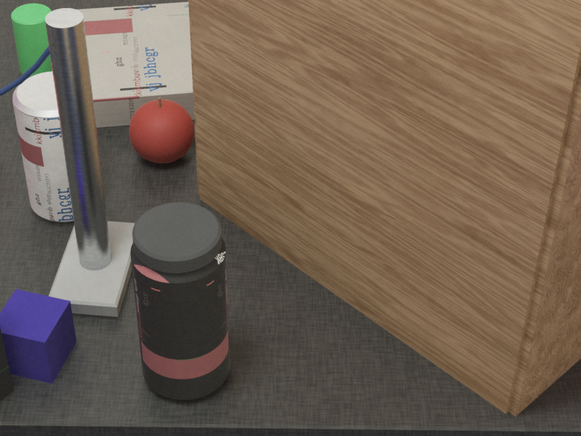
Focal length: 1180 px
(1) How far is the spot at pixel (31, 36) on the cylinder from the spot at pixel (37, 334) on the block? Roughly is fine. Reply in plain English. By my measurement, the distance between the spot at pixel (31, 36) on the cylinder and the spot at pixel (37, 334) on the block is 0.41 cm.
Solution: About 0.41 meters, going by the photo. Is 0.41 cm a typo?
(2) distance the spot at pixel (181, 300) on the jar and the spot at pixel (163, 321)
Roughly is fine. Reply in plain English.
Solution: I get 0.03 meters.
